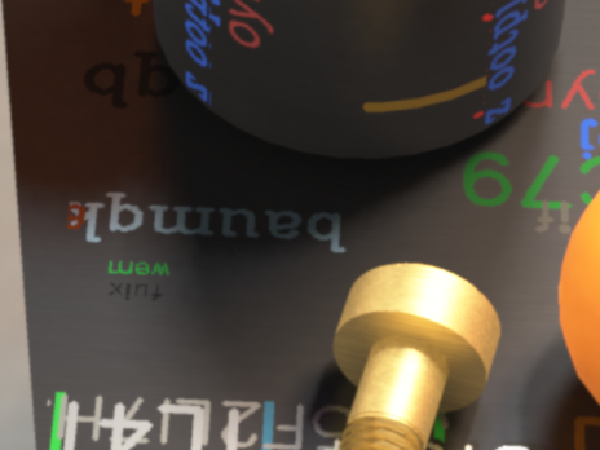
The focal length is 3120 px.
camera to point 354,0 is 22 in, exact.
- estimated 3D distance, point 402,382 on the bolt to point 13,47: 4.9 in
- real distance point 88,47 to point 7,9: 0.8 in
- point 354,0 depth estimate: 22 in
